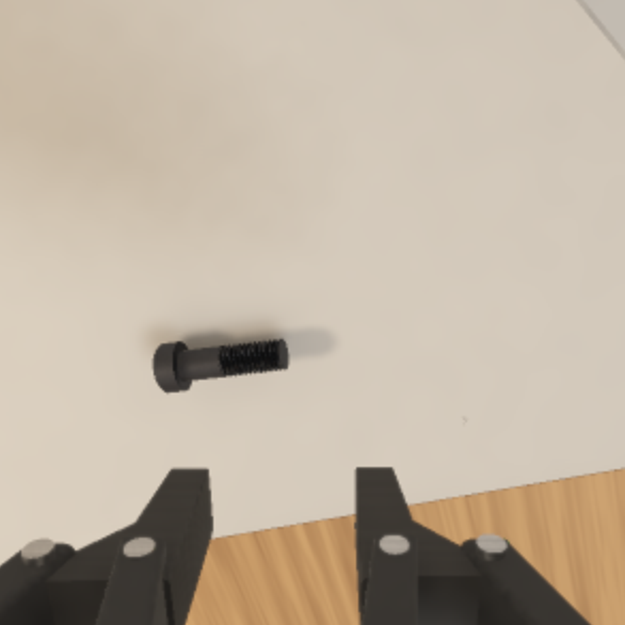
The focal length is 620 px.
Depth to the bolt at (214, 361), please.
About 224mm.
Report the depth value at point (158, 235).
Point (158, 235) sits about 226mm away.
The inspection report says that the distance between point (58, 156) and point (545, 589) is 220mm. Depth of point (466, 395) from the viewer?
It's 252mm away.
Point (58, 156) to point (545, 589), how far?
I'll go with the given 220mm.
